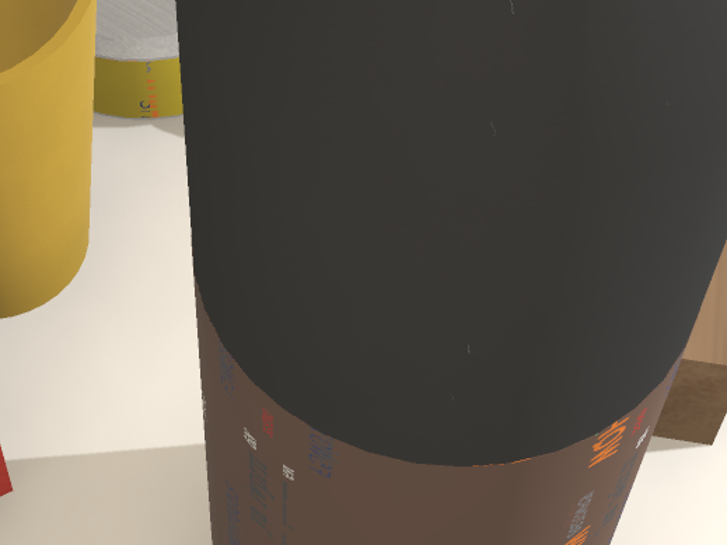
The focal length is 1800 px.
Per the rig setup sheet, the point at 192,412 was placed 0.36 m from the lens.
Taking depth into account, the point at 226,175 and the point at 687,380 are 0.168 m apart.
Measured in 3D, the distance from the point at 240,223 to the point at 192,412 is 0.165 m.
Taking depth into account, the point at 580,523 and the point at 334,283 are 0.075 m apart.
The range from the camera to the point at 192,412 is 0.36 m.
